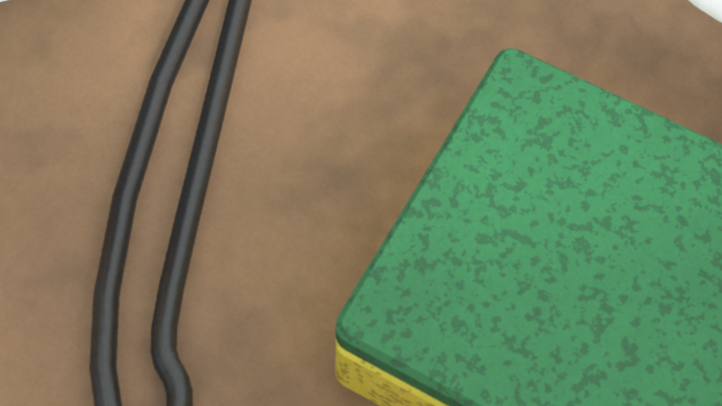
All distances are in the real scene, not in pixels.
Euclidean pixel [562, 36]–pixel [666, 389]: 0.086 m
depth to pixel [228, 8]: 0.229 m
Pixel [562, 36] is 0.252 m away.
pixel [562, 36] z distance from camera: 0.252 m
